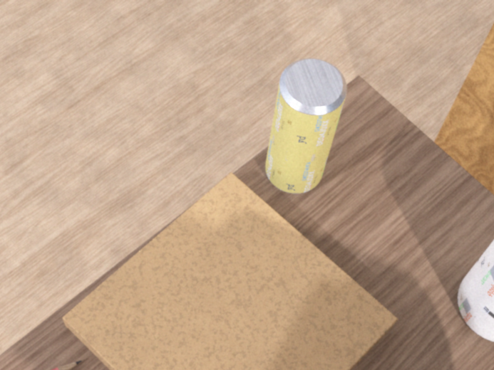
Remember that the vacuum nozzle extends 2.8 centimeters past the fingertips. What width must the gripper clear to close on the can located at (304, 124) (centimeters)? 5
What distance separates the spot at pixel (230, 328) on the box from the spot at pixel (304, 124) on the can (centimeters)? 17.5
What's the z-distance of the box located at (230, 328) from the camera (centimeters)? 69
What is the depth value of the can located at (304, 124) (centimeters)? 65.9
